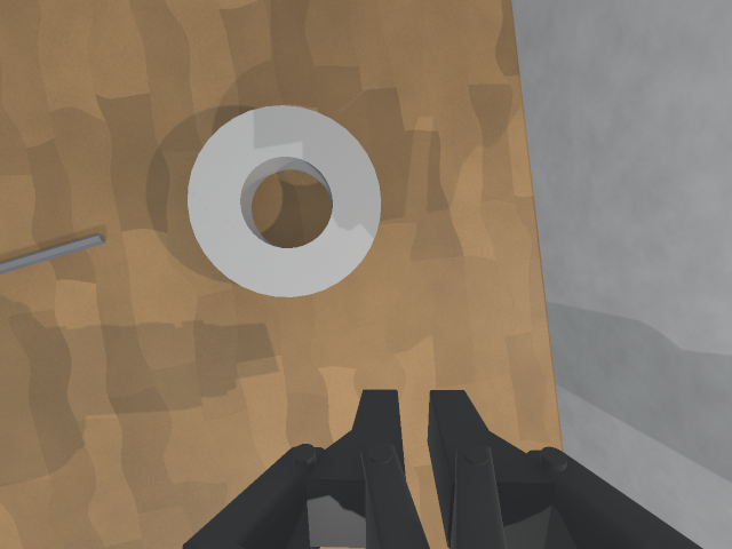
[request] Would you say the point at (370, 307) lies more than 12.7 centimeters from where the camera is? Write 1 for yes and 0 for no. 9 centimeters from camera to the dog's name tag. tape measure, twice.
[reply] 1
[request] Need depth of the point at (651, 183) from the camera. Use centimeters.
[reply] 44
